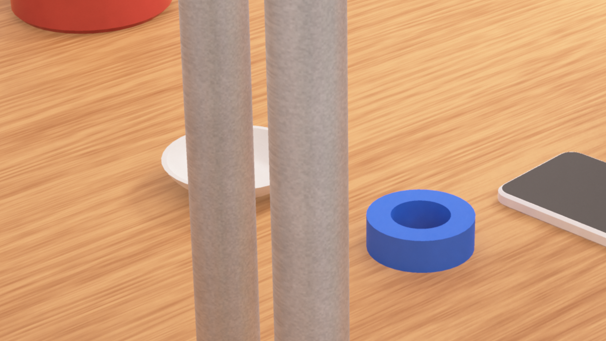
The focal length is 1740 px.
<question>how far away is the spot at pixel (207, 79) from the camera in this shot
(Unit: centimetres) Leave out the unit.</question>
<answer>66.7</answer>
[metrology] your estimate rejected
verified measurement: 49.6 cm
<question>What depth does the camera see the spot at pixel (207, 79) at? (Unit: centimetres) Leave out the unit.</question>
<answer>49.6</answer>
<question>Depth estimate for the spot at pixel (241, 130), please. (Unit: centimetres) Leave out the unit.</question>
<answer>50.6</answer>
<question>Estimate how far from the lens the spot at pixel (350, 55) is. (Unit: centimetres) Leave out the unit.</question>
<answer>86.6</answer>
